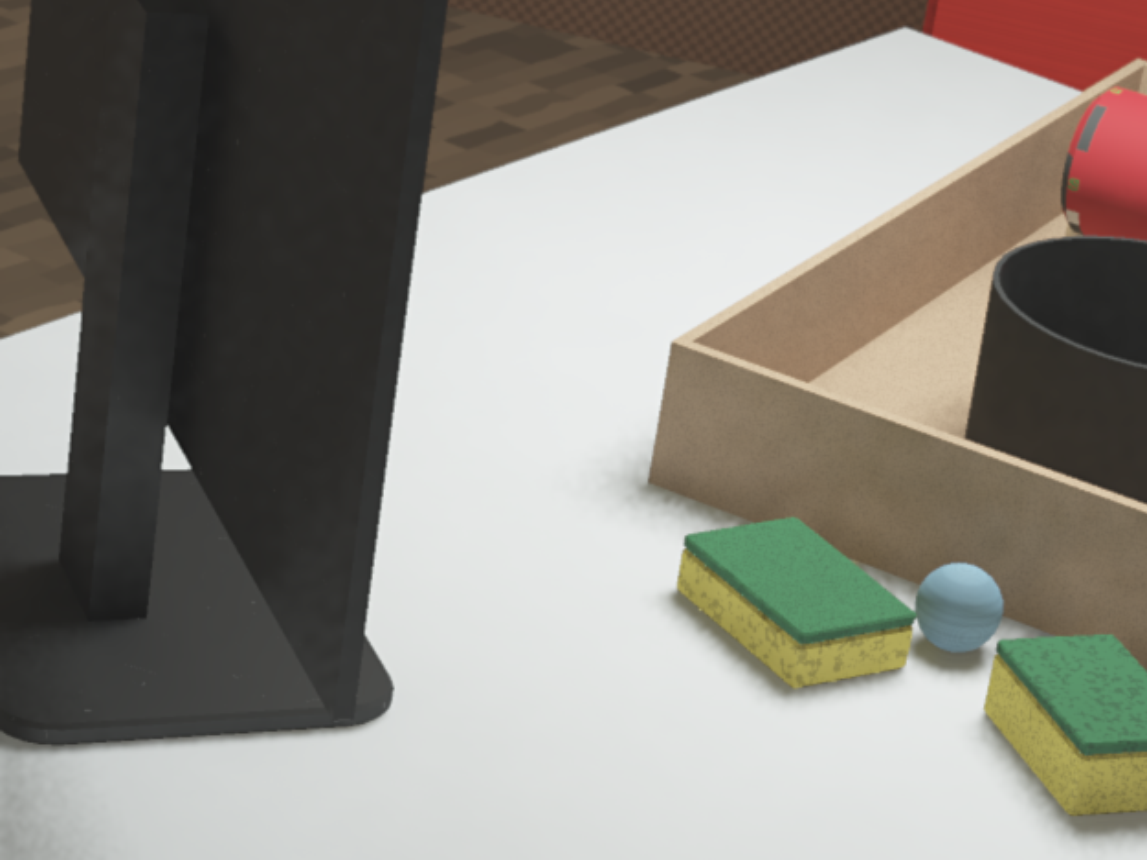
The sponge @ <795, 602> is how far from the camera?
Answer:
approx. 1.62 m
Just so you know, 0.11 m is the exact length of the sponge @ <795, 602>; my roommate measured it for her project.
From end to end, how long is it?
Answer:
0.11 m
